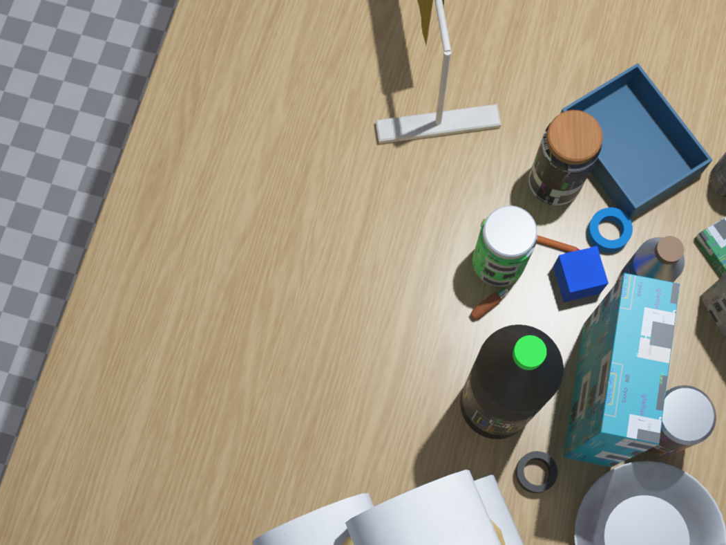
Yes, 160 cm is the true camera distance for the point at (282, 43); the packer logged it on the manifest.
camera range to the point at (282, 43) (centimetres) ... 160
